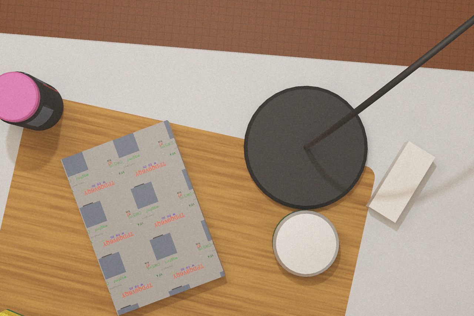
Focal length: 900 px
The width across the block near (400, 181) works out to 4.3 cm.
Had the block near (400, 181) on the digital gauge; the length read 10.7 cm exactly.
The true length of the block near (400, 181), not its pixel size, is 10.7 cm.
